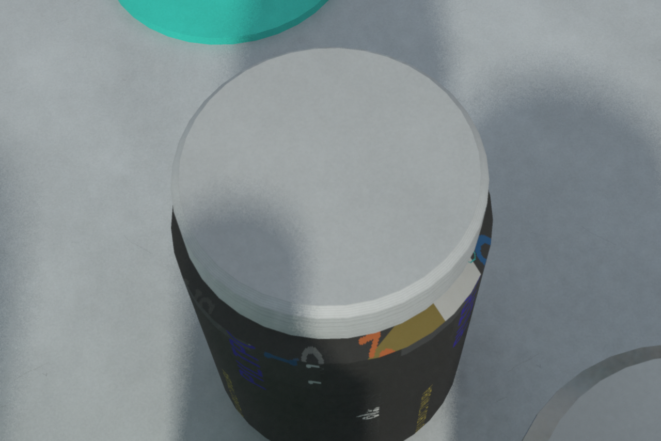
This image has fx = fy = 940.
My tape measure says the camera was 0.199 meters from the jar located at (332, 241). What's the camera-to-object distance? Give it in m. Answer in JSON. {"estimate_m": 0.199}
